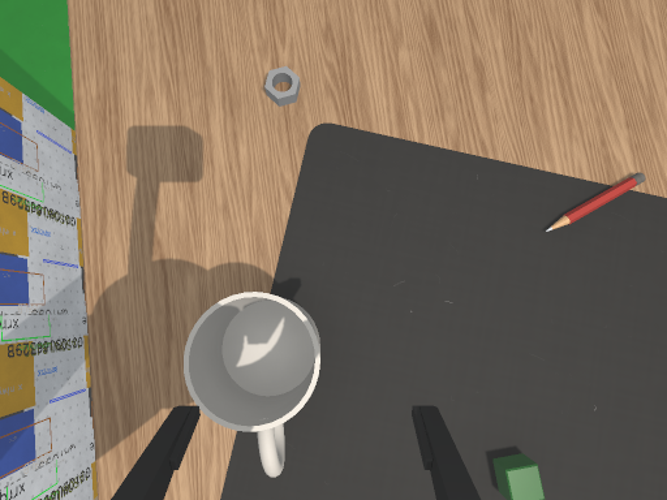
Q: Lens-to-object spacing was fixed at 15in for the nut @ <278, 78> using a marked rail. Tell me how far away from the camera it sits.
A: 15in
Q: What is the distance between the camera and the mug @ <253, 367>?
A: 13.6in
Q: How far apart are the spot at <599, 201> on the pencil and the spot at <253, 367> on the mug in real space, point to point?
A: 13.2in
